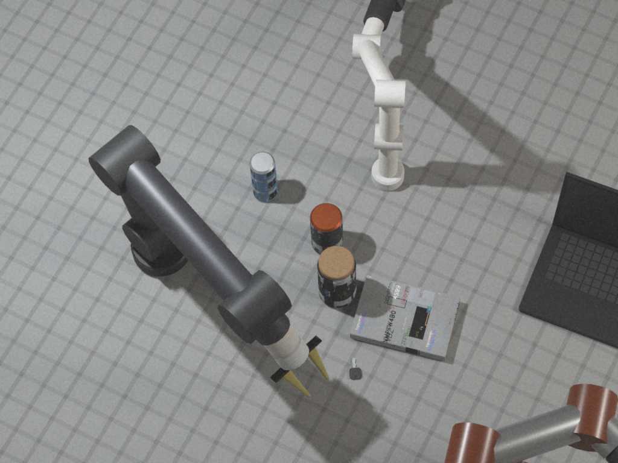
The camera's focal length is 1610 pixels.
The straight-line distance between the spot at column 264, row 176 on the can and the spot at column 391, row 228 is 0.3 m.
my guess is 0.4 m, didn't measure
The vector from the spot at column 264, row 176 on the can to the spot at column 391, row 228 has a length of 0.3 m.
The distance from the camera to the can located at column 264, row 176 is 3.3 m.
